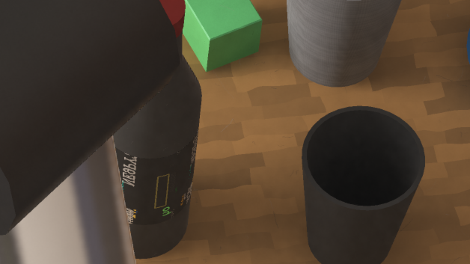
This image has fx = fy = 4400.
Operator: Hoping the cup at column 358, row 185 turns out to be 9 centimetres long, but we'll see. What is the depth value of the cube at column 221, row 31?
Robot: The camera is 273 centimetres from the cube at column 221, row 31.
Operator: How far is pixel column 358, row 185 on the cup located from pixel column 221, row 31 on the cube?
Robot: I'd say 13 centimetres.
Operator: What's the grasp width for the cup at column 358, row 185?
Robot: 7 centimetres
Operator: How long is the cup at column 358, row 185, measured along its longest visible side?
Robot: I'd say 10 centimetres.
